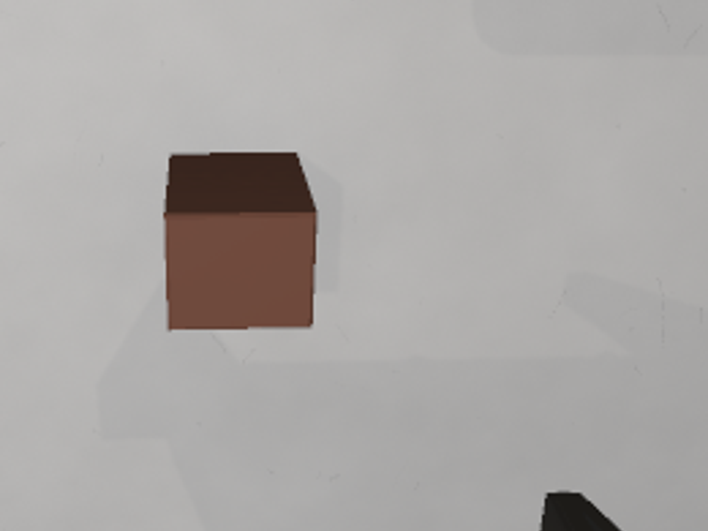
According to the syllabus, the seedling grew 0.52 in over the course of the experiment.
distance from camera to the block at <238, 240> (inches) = 8
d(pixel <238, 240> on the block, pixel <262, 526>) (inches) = 6
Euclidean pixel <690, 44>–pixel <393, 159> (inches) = 4
